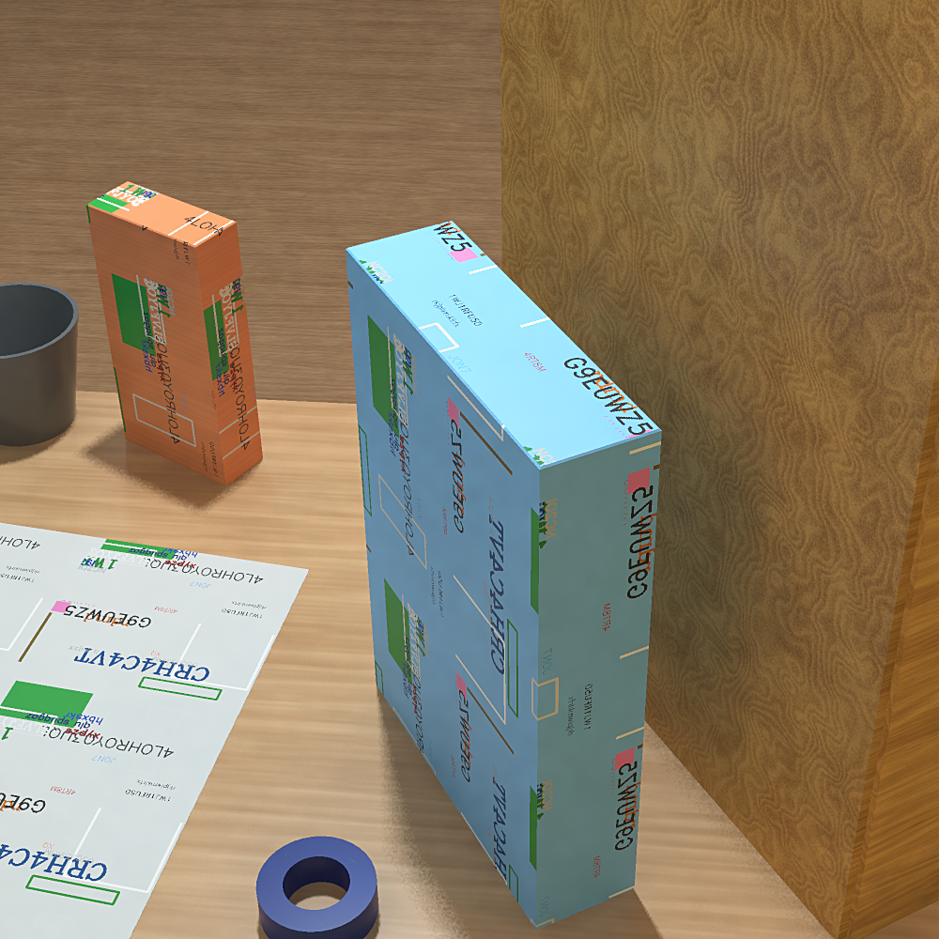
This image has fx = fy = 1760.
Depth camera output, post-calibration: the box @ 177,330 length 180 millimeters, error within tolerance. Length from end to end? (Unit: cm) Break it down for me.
Actual size ≈ 18.0 cm (given)
So the length is 18.0 cm.
